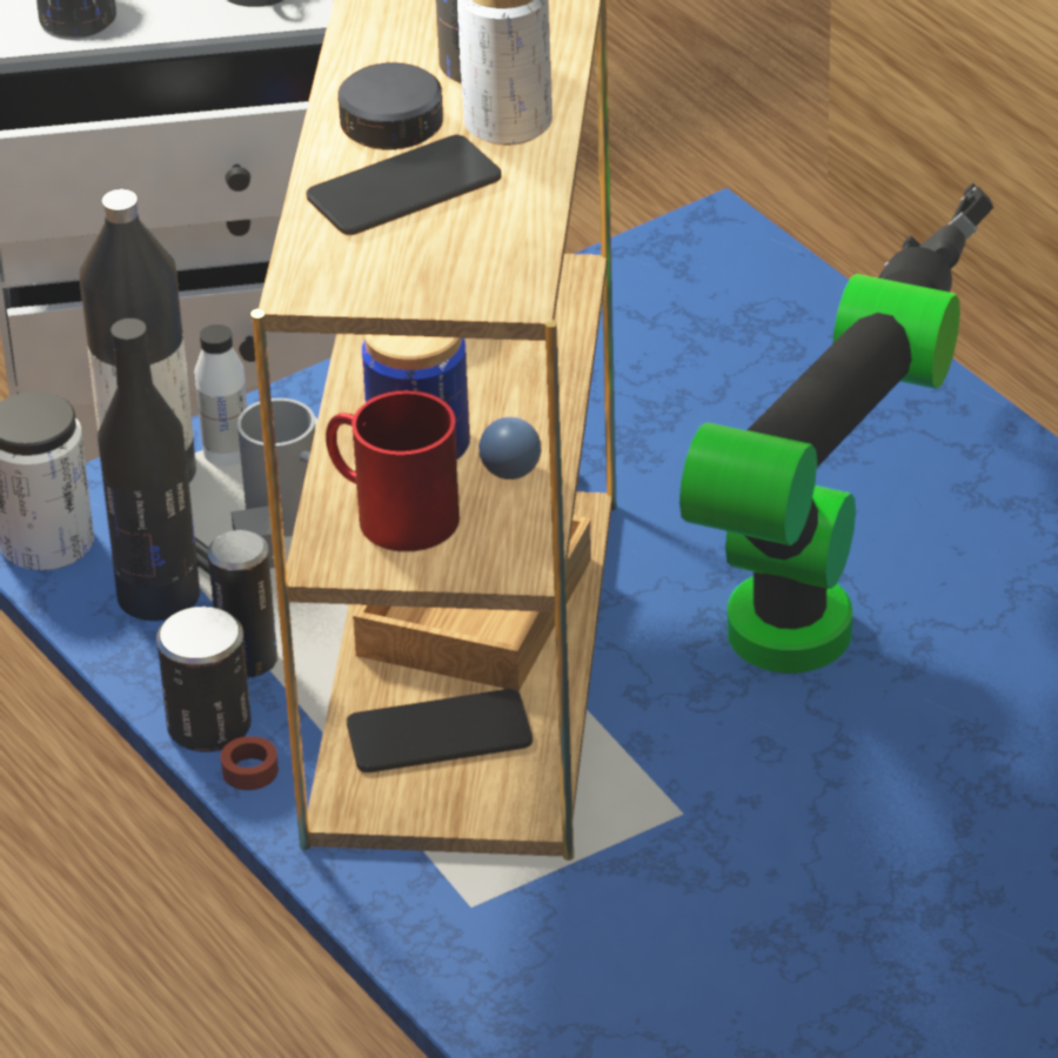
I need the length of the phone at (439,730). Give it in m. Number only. 0.15
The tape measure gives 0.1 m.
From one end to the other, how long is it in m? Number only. 0.1
